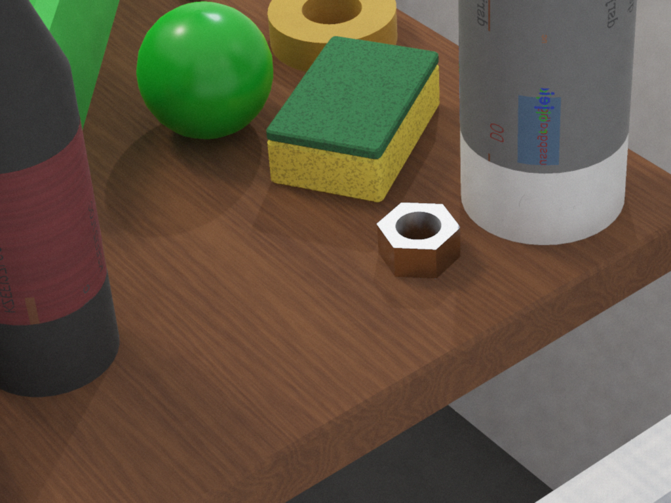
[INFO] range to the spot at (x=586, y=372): 63.8 in.
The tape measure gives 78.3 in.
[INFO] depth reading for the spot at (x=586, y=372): 78.3 in.
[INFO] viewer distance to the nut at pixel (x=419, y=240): 36.6 in.
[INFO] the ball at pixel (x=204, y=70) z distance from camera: 39.1 in.
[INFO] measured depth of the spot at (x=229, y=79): 39.3 in.
